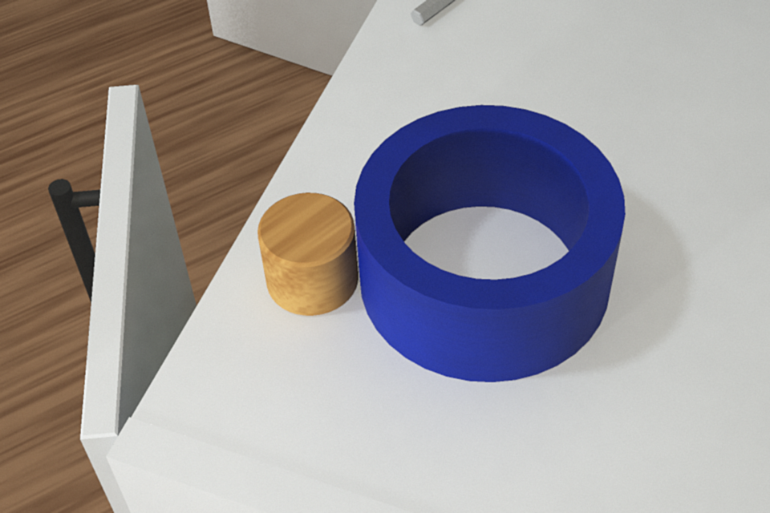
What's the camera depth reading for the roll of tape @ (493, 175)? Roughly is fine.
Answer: approx. 50 centimetres
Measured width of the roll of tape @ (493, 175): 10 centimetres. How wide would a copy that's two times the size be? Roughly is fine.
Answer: 20 centimetres
